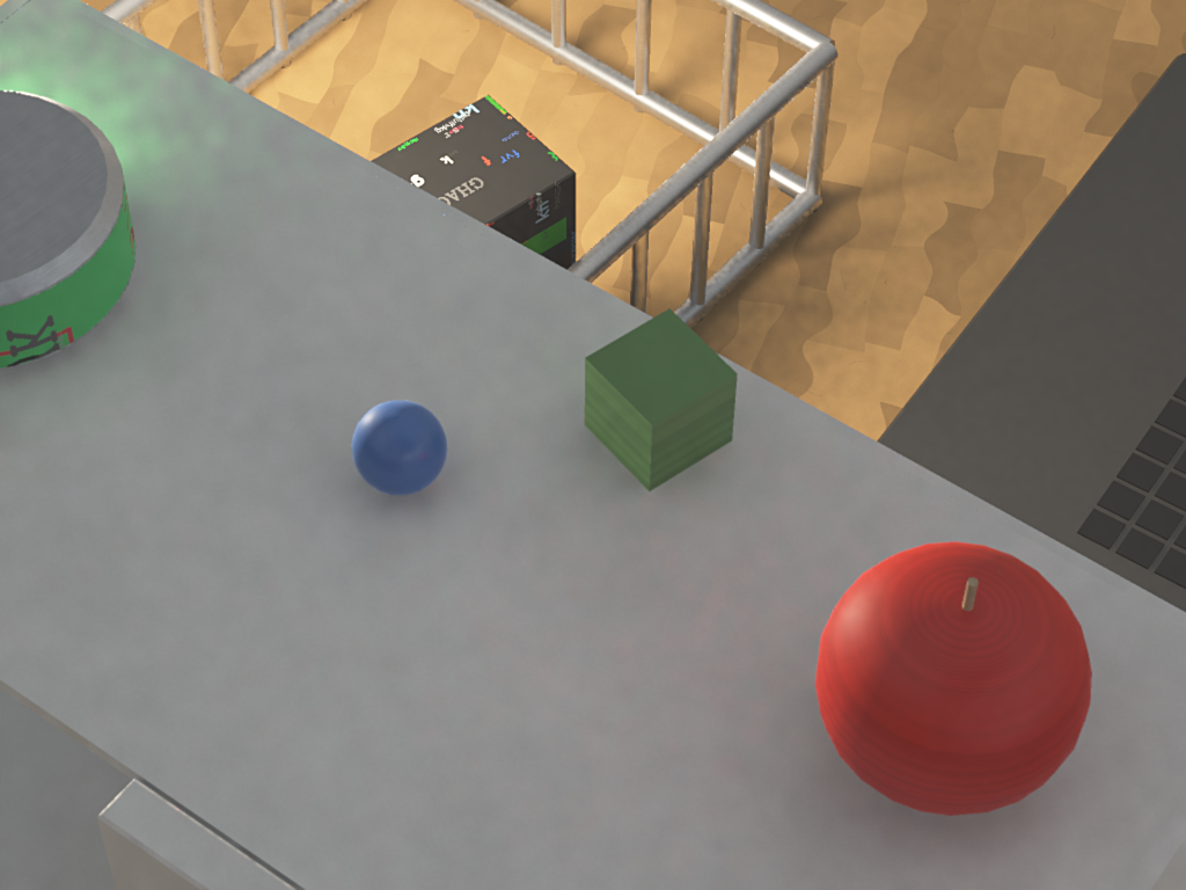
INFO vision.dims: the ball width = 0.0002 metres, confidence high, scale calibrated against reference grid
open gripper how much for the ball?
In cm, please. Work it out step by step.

0.0002 metres can't be right, so I'll go by the picture.
Depth ≈ 71.4 cm
Edge pixels: (366, 481), (432, 414)
Span in the image = √((432 - 366)² + (481 - 414)²) = 94 px
Focal length ≈ 2670 px
Physical span = depth × span in the image / focal length = 71.4 × 94 / 2670 = 2.5 cm
